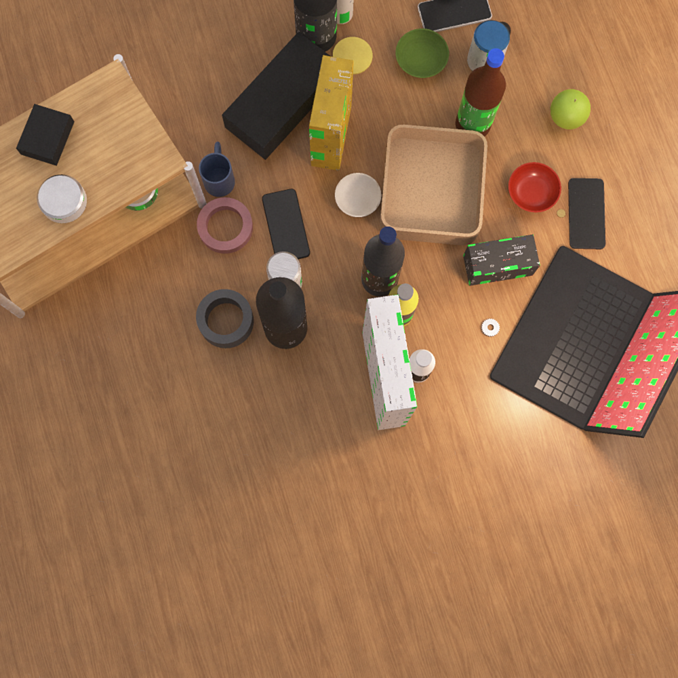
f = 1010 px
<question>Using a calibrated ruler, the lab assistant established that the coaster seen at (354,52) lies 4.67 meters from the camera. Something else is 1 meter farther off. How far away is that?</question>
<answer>5.67 meters.</answer>
